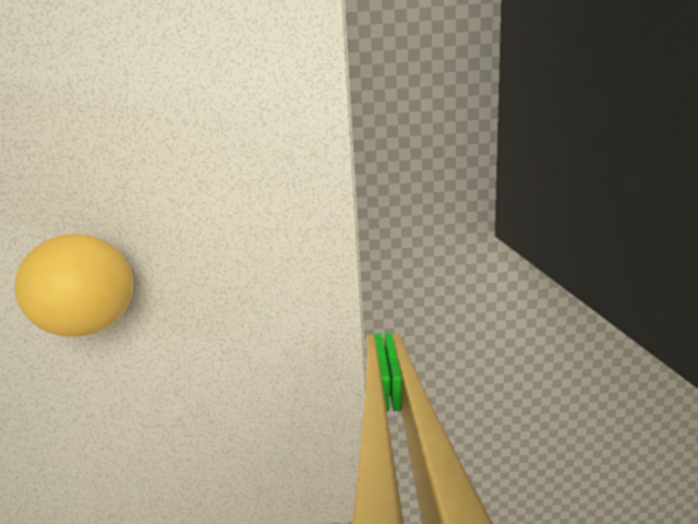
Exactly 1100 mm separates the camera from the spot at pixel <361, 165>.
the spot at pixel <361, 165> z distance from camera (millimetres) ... 1100
